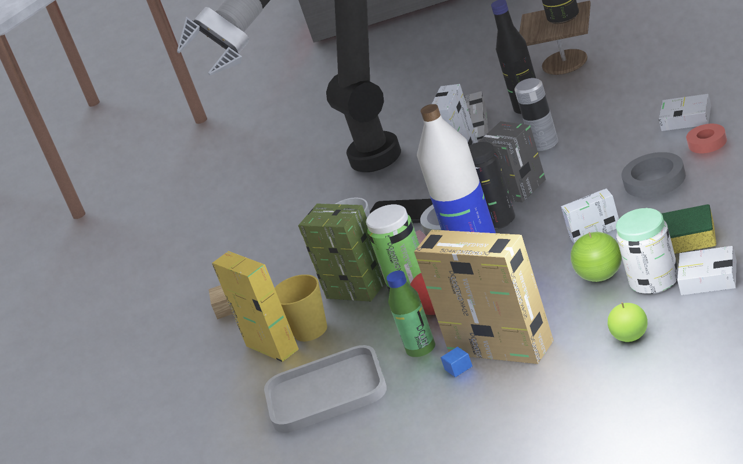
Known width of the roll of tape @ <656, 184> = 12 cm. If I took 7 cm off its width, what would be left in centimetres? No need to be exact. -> 5 cm
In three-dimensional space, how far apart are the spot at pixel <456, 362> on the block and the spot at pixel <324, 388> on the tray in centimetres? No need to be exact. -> about 26 cm
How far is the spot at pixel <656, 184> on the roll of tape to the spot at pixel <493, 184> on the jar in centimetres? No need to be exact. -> about 31 cm
